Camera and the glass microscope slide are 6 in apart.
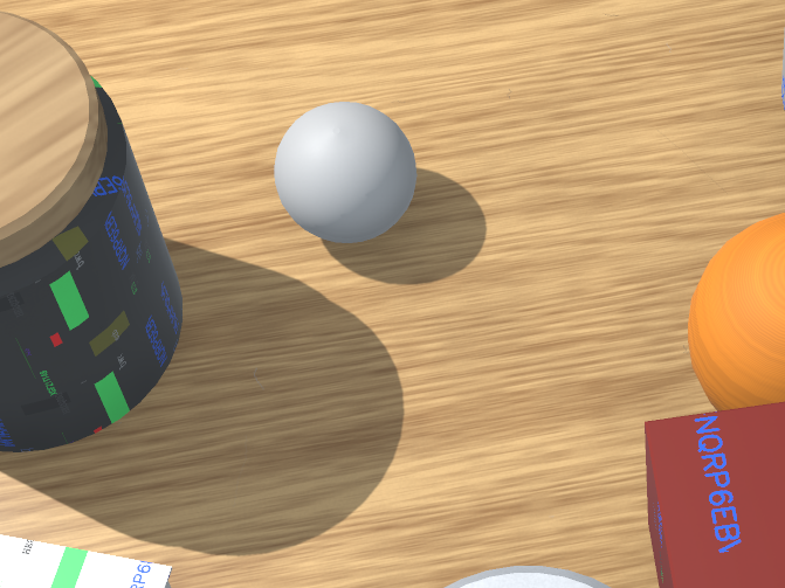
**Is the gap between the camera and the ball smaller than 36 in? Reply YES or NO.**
YES

